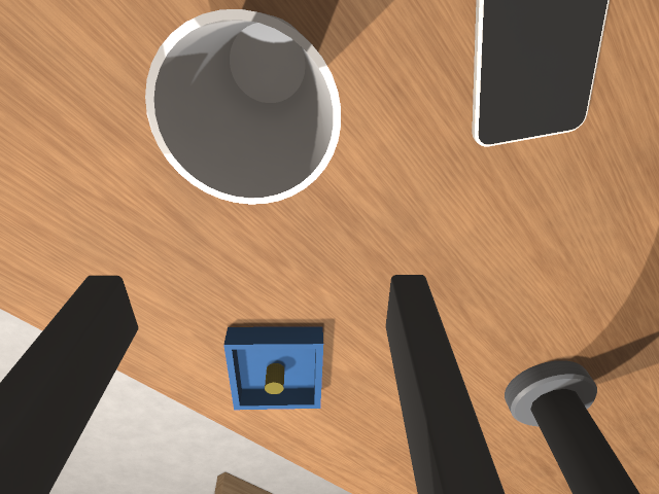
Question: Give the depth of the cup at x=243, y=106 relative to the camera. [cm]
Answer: Looks like 23.7 cm.

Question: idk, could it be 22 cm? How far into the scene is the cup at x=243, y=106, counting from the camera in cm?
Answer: It's 23.7 cm away.

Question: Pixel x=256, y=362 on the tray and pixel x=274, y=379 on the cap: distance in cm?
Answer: Looks like 2.6 cm.

